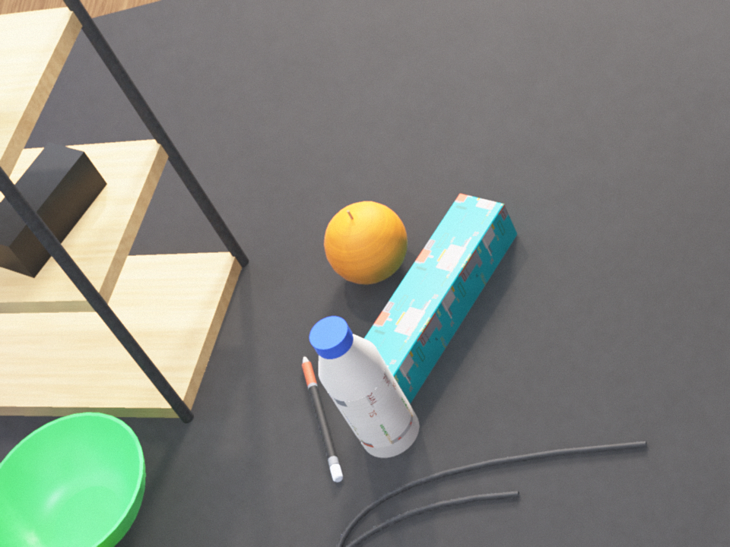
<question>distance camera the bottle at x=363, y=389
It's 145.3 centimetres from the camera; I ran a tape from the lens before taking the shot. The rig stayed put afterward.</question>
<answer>145.3 centimetres</answer>
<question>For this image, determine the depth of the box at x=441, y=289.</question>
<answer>157.3 centimetres</answer>
